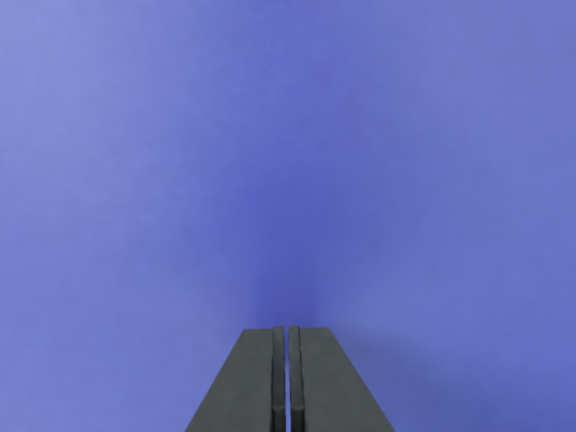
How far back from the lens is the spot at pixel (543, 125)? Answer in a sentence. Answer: Seen from the camera, the spot at pixel (543, 125) lies at a depth of 107 mm.
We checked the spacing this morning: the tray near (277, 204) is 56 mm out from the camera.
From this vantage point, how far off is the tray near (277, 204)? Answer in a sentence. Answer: The z-distance from the camera to the tray near (277, 204) is 56 mm.
